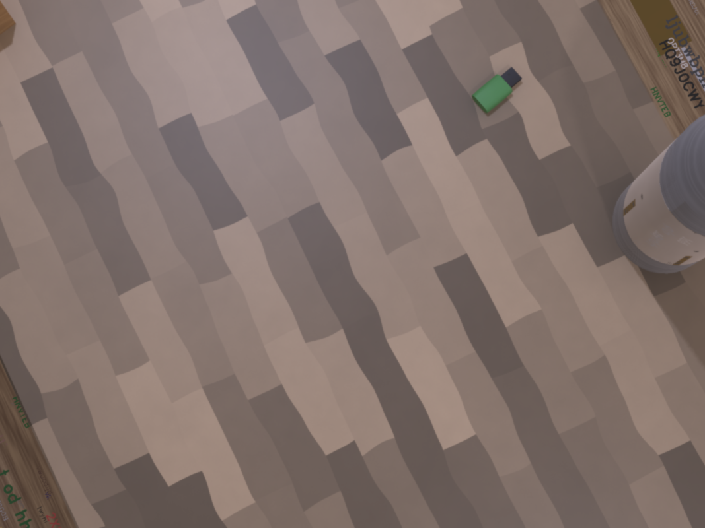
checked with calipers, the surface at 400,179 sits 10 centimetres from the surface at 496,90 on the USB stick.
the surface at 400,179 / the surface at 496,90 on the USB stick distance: 10 centimetres
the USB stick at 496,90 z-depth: 104 centimetres
